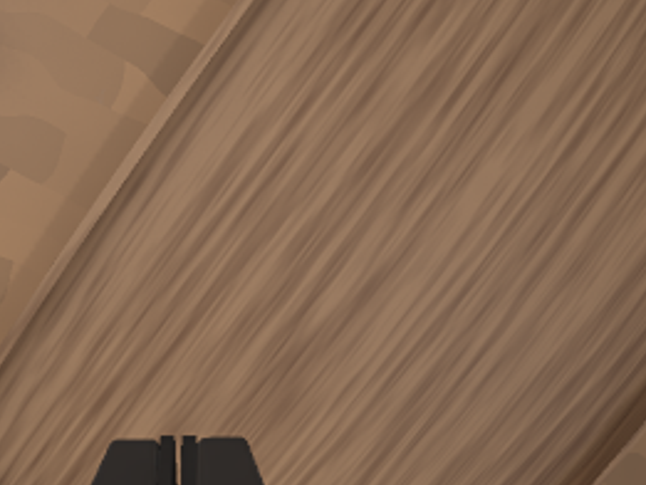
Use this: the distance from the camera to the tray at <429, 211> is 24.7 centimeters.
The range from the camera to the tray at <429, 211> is 24.7 centimeters.
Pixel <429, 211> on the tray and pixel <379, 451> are 8.4 centimeters apart.
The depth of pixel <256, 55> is 22.8 centimeters.
